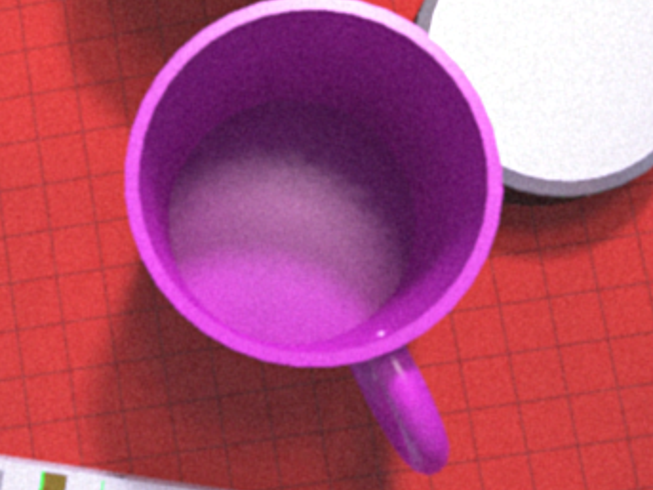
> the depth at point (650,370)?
33.2 centimetres
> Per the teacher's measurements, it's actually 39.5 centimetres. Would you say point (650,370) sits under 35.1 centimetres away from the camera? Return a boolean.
false
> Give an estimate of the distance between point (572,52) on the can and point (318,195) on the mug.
10.3 centimetres
